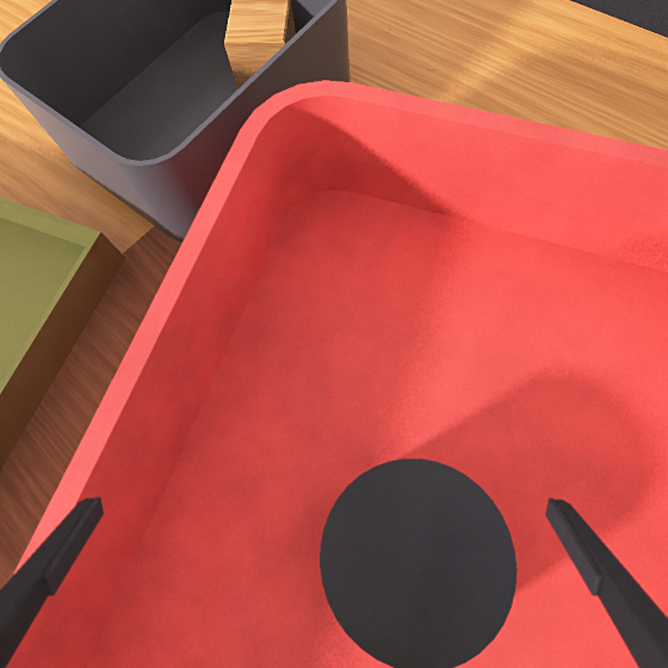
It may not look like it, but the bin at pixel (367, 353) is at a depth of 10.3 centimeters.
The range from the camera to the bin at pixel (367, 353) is 10.3 centimeters.
